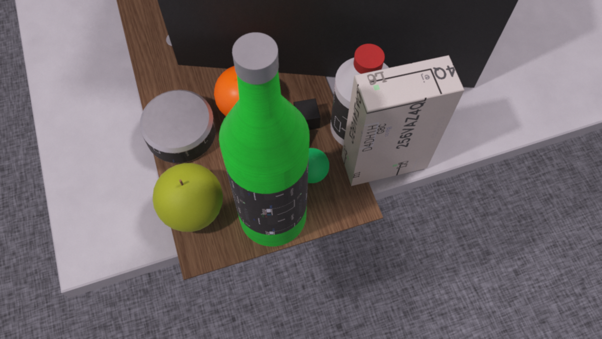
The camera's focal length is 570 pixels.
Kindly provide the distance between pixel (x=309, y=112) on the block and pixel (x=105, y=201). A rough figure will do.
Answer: 0.26m or so.
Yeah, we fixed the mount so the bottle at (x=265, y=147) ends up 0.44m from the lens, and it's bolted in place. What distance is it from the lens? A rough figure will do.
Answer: 0.44m.
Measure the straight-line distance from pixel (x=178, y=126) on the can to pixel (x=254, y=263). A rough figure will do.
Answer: 0.94m
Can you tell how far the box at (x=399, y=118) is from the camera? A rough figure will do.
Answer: 0.54m from the camera.
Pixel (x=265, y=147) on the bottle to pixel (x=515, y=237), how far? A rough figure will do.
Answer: 1.31m
